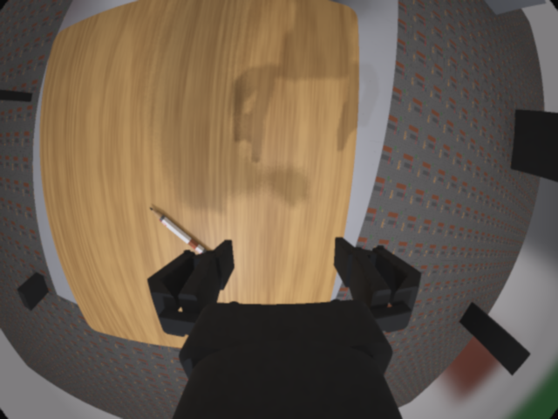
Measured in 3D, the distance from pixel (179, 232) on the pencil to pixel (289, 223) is 13 cm.
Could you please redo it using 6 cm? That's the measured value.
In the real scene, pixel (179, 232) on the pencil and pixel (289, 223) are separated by 6 cm, point to point.
